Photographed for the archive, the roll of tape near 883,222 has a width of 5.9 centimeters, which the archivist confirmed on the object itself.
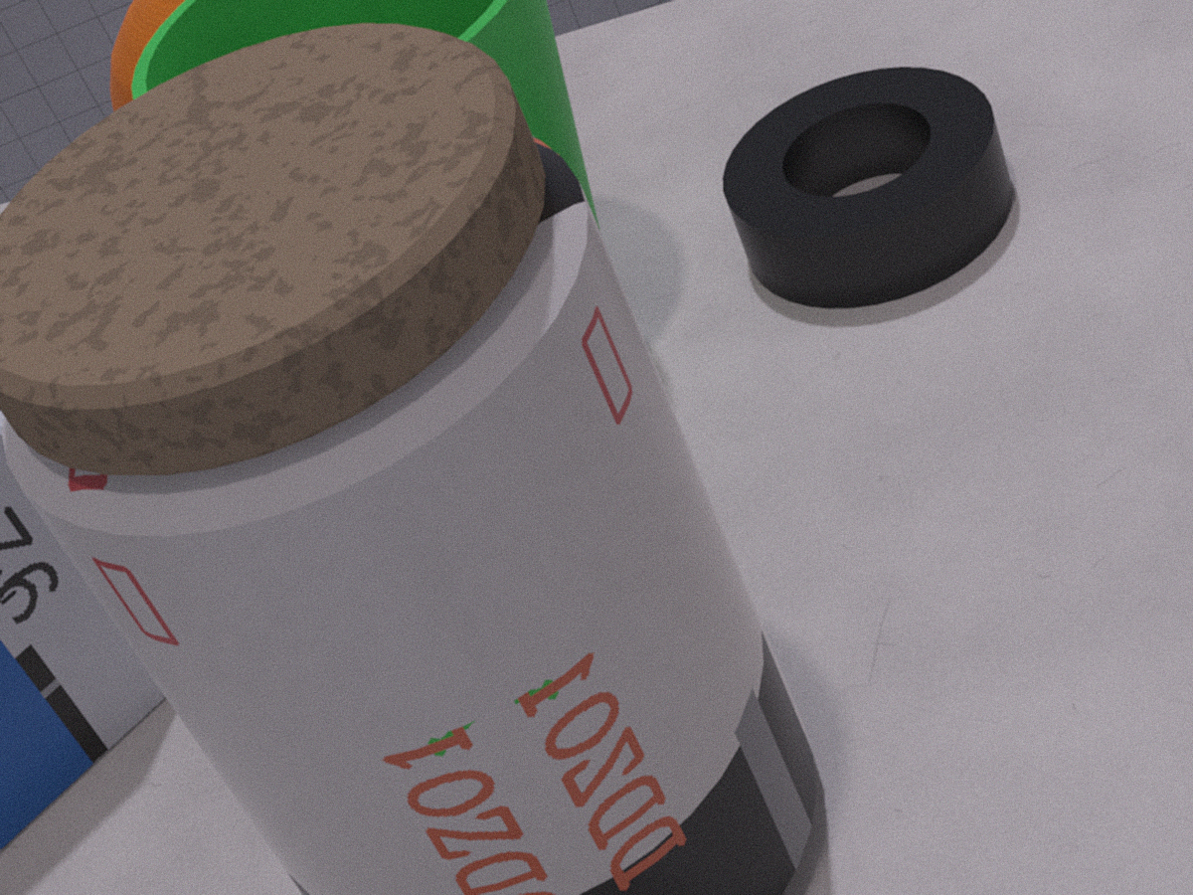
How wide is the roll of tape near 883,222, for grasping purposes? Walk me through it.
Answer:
Physical size = 5.9 cm (your figure)
No estimate is needed, so the answer is 5.9 cm.
